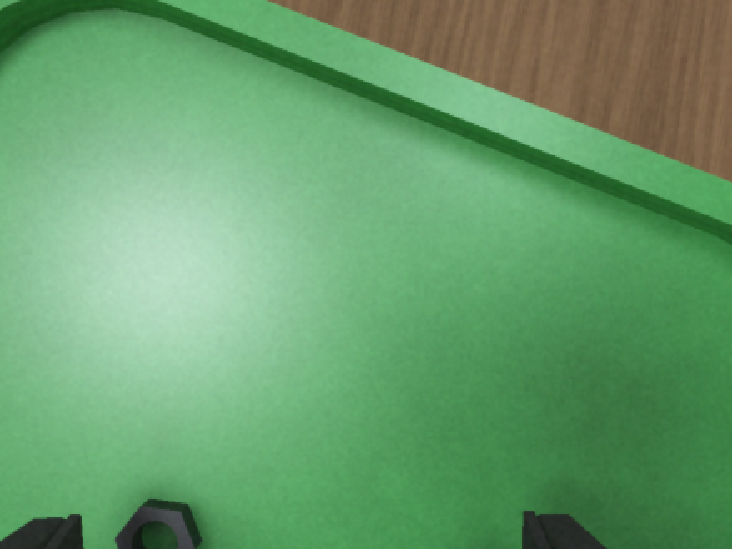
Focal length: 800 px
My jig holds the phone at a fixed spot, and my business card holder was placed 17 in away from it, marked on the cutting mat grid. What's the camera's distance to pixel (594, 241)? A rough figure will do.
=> 6 in.
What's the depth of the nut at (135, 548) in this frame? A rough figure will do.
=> 6 in.
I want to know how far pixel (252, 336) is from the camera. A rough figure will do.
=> 6 in.
